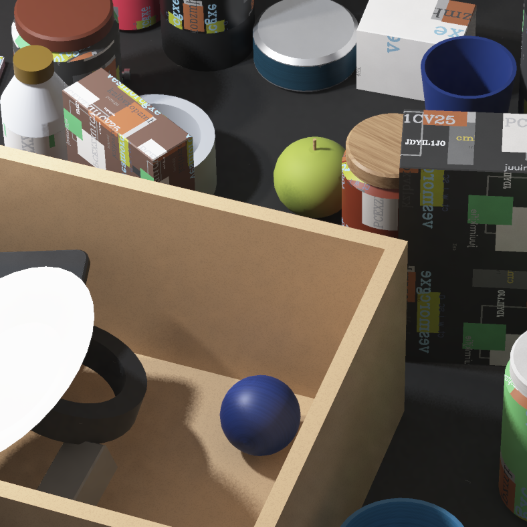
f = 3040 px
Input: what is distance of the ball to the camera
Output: 2.11 m.
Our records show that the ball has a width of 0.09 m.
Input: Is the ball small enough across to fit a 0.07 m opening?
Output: No
